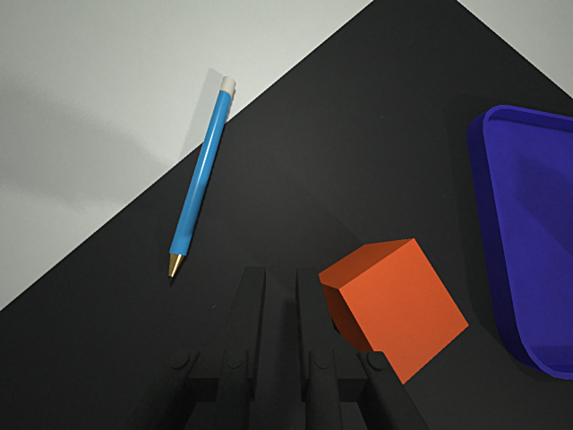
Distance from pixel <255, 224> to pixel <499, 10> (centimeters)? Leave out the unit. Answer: 34.4
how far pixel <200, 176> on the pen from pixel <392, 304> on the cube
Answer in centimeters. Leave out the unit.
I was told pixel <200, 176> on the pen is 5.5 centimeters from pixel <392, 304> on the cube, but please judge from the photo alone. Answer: 12
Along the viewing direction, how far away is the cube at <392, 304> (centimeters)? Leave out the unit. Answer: 8.9
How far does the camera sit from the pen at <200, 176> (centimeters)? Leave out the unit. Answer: 12.3
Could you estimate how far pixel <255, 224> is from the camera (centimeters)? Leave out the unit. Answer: 13.1
